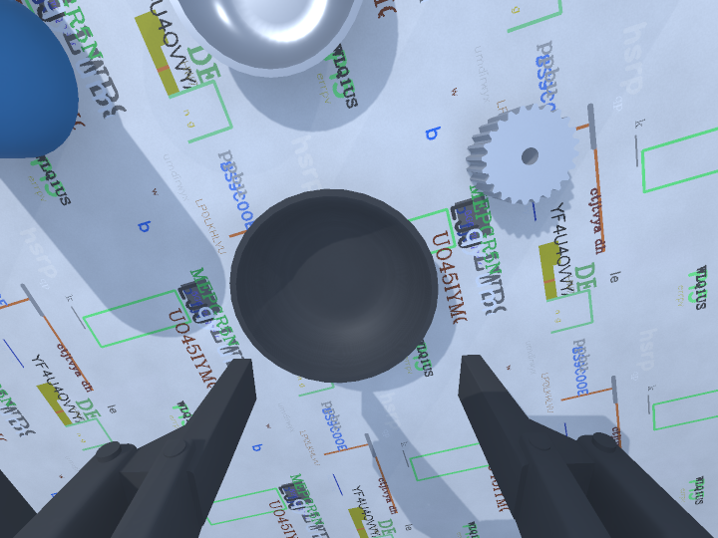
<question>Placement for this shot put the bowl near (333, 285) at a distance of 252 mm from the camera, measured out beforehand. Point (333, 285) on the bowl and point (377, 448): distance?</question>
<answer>~167 mm</answer>
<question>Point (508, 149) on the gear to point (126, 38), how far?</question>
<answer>~245 mm</answer>
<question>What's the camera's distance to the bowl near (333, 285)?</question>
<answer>252 mm</answer>
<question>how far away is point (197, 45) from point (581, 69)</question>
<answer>~242 mm</answer>
